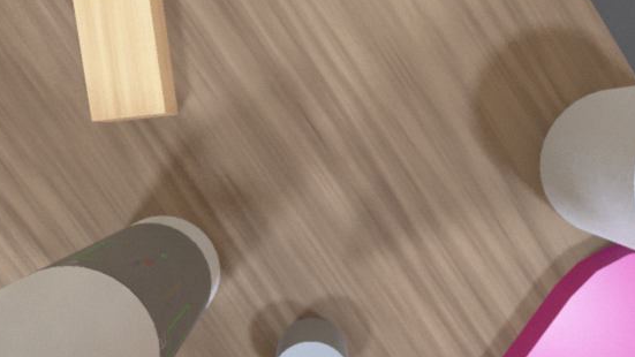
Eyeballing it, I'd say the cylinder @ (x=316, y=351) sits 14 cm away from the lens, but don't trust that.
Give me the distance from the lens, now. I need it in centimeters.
17.3
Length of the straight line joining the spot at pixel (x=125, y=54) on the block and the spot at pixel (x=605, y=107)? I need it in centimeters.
16.7
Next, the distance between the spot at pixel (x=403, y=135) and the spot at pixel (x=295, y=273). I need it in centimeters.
7.1
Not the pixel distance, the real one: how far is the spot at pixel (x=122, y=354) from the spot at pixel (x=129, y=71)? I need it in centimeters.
10.4
